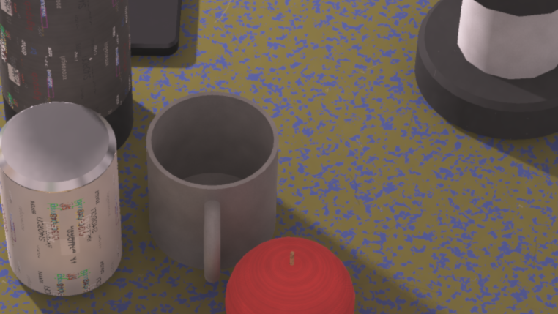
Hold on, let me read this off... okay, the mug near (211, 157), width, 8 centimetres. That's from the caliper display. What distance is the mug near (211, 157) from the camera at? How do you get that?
Actual span ≈ 8.0 cm (from the question)
Edges: (148, 187), (276, 187)
Apparent span = 276 - 148 = 128 px
Focal length ≈ 1960 px
Distance = focal length · actual span / apparent span = 1960 · 8.0 / 128 = 122.5 cm
